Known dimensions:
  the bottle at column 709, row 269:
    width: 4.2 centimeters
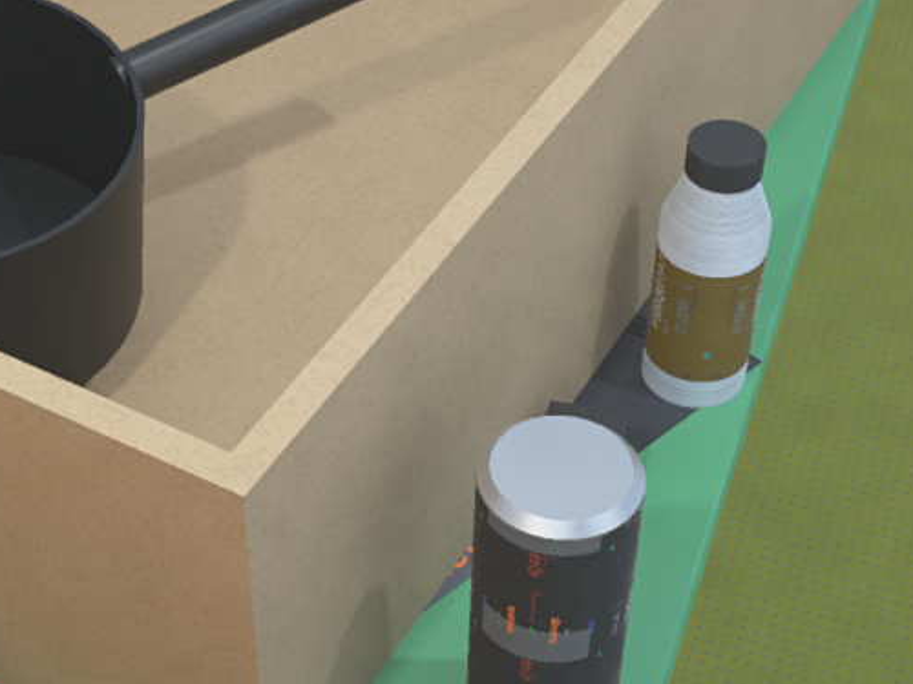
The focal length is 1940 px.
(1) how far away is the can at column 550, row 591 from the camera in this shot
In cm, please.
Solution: 61
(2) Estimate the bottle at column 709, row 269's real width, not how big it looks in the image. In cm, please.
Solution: 4.2
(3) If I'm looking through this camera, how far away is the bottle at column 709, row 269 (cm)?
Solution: 75.9
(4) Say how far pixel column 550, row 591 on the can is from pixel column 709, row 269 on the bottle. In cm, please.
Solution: 20.1
